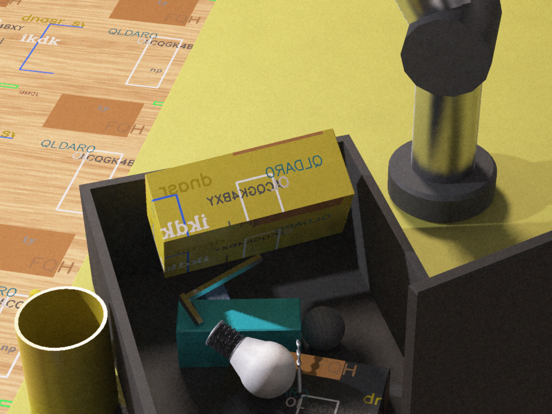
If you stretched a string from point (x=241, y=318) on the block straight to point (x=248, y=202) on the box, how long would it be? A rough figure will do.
12 cm

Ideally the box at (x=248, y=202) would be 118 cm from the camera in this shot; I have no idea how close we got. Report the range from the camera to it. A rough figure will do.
116 cm

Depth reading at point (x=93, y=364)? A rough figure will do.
115 cm

